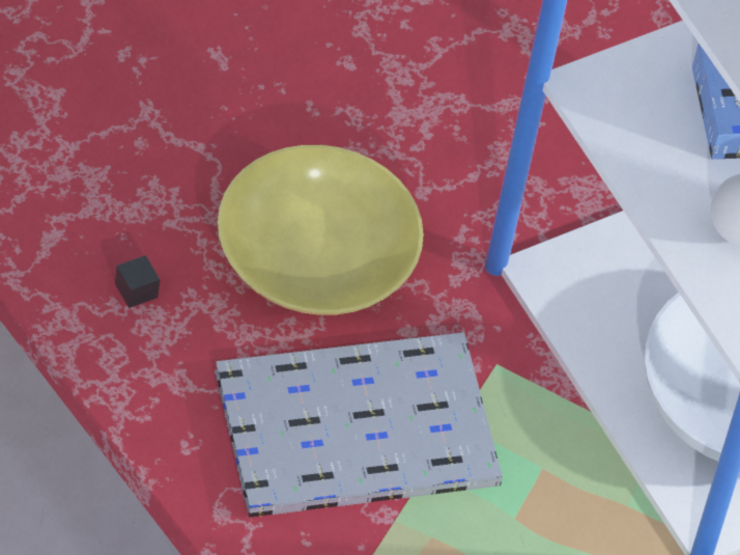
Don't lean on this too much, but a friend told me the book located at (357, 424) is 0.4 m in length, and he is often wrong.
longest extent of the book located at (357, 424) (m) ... 0.2
